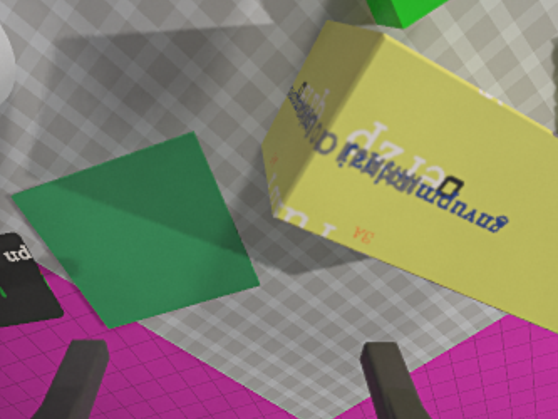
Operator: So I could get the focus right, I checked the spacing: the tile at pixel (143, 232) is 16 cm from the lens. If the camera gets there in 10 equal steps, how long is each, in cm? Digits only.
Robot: 1.6
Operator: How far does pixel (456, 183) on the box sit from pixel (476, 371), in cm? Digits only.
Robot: 18.3
